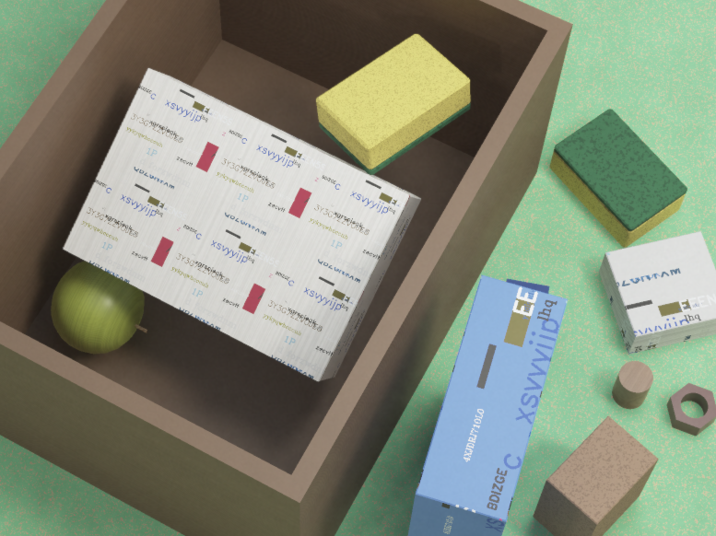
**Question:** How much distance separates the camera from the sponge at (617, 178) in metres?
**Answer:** 1.44

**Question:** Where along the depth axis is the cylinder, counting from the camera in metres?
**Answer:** 1.36

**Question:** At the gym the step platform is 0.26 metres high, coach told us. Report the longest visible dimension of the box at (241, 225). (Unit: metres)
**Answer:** 0.22

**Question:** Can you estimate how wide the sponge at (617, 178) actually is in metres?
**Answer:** 0.07

